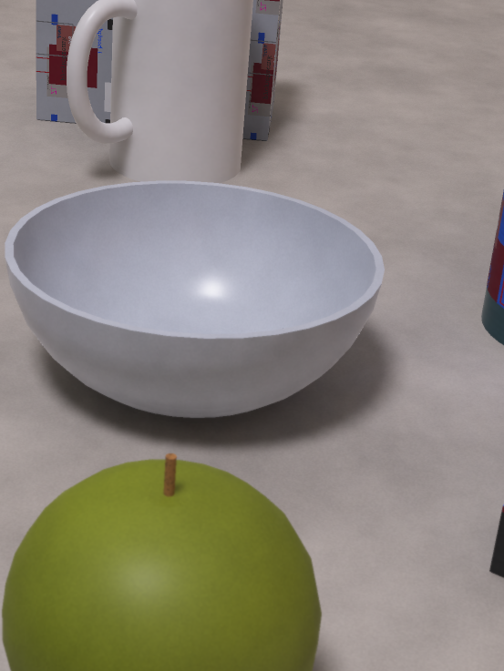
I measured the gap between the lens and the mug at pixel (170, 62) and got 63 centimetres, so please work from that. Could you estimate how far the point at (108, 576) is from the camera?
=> 28.2 centimetres.
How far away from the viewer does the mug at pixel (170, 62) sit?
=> 63 centimetres.
